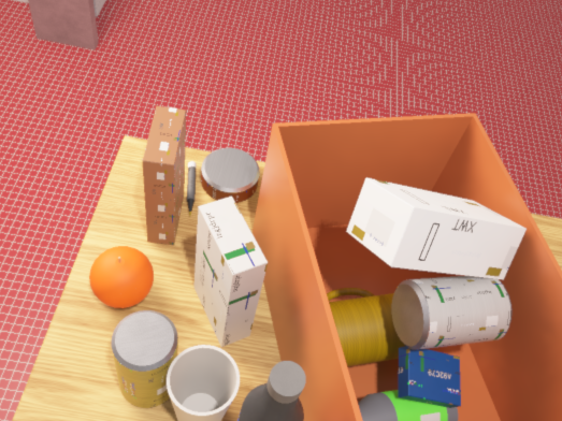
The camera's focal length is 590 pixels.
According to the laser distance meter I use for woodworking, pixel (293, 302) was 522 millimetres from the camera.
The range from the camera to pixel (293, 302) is 522 millimetres.
